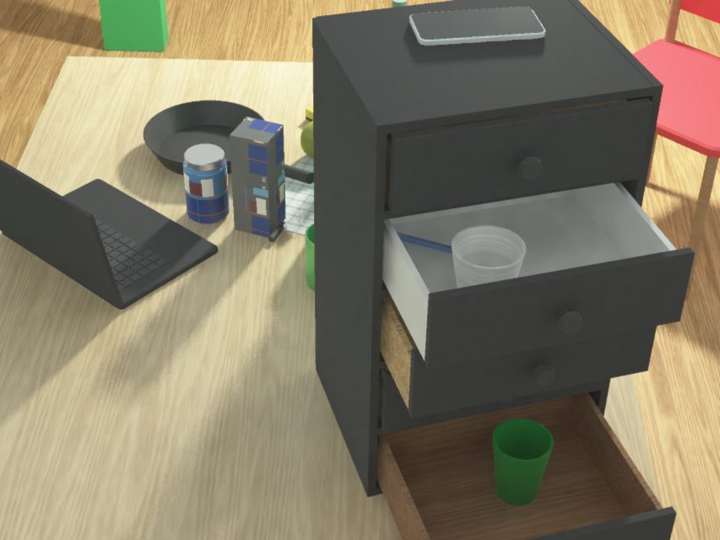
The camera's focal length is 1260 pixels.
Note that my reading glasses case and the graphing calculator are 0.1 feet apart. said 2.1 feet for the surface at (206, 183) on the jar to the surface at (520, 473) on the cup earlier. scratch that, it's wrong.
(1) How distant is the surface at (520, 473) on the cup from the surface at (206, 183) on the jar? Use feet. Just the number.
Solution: 2.7
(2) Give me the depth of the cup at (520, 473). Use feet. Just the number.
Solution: 5.5
